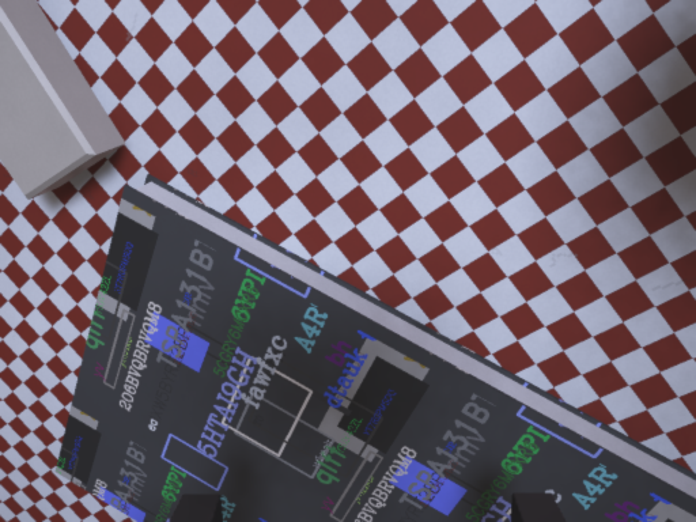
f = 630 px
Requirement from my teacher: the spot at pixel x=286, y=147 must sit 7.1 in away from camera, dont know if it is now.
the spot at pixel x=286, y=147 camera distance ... 7 in
